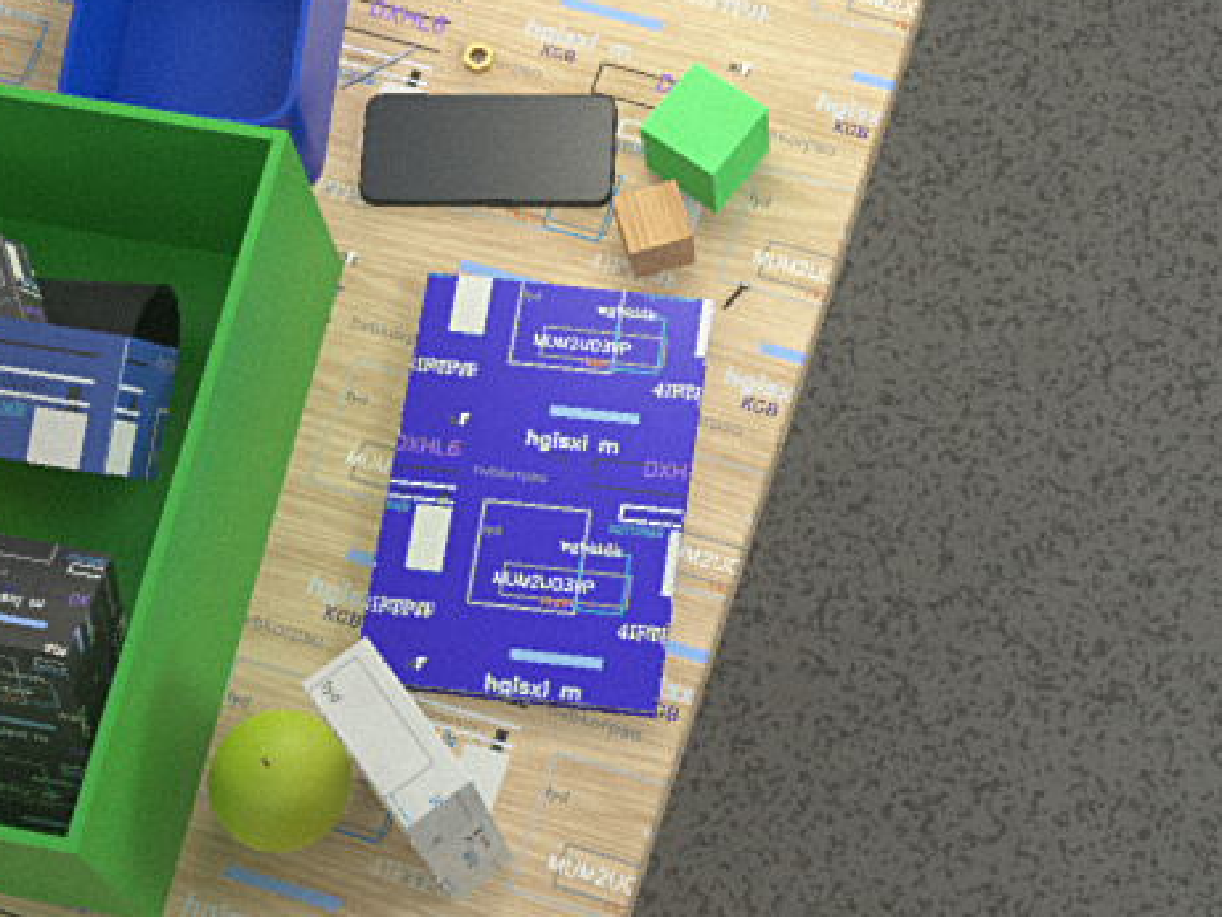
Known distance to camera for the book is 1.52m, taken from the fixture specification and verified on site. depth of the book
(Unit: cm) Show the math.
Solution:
Distance ~ 152.0 cm (from the question)
Answer: 152.0 cm
